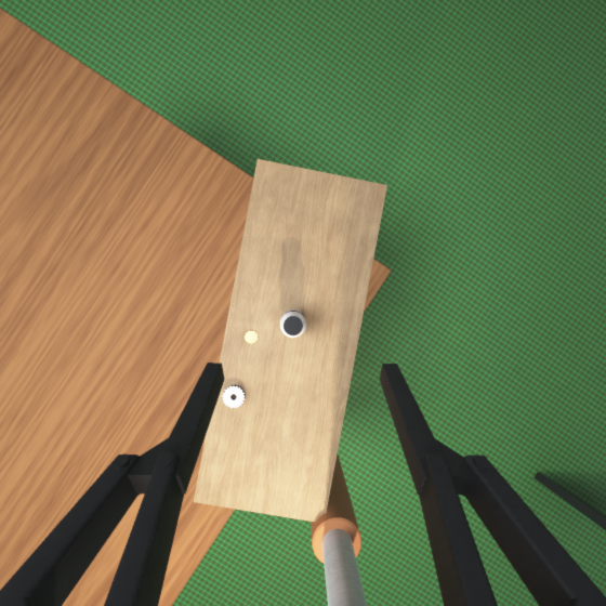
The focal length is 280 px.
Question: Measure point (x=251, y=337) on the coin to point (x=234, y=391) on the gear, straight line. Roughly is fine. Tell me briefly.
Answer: About 10 cm apart.

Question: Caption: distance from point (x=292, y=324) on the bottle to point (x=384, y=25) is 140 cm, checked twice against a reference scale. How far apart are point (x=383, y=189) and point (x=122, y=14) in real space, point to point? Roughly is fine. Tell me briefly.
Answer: 140 cm

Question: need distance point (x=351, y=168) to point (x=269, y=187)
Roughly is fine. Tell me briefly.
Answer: Straight line: 76 cm.

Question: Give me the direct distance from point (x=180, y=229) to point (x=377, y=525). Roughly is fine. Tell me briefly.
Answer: 133 cm

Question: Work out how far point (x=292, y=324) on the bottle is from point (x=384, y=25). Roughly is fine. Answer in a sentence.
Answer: It comes to 140 cm.

